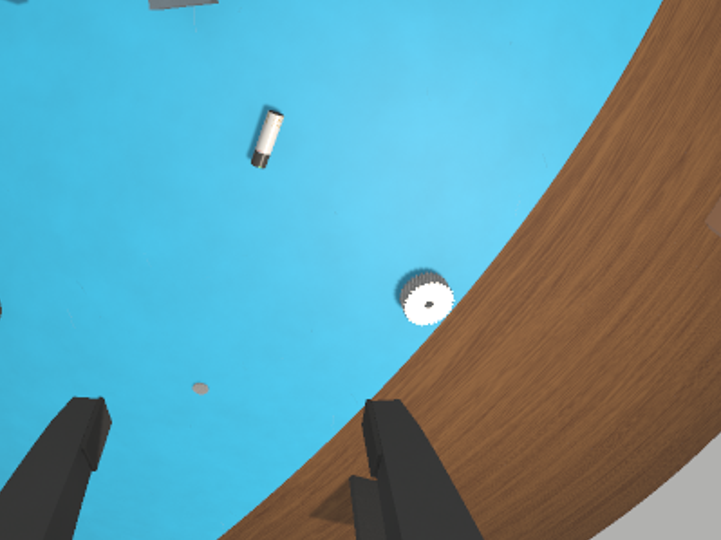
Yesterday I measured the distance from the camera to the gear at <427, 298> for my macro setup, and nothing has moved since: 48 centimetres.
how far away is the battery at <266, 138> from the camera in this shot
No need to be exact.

37 centimetres

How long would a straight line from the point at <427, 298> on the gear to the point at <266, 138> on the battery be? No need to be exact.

23 centimetres

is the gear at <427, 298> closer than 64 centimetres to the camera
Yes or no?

yes

